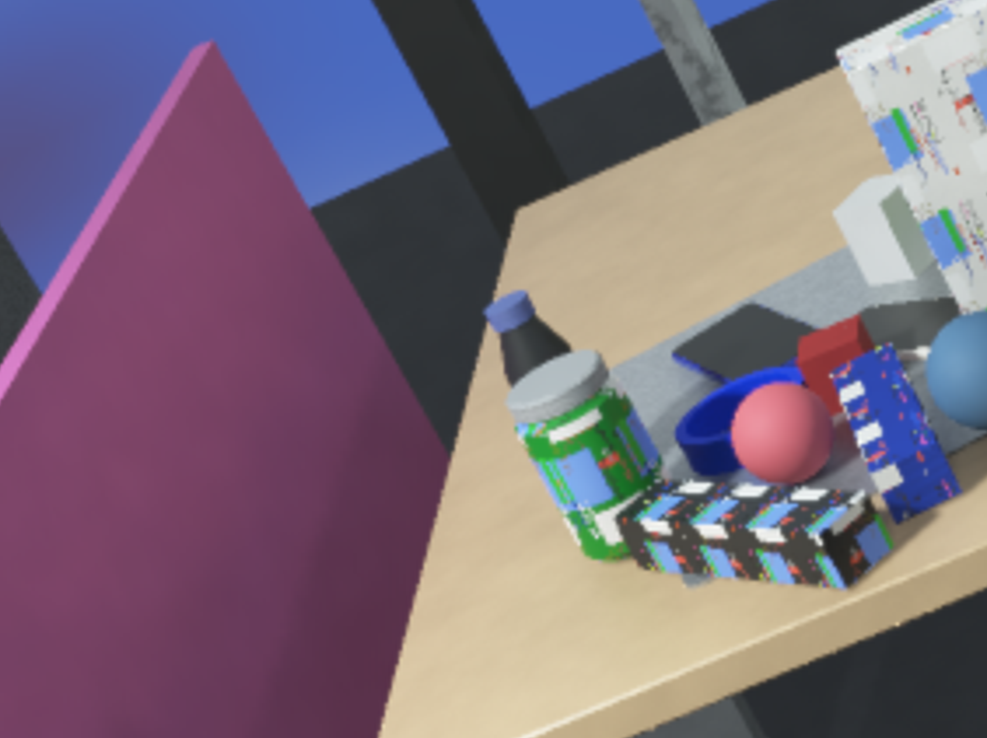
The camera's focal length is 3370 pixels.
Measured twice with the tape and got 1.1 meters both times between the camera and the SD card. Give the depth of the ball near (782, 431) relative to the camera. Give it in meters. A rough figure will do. approximately 2 meters
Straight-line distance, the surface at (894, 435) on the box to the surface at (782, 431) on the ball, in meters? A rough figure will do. approximately 0.1 meters
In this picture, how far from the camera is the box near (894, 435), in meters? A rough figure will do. approximately 2 meters
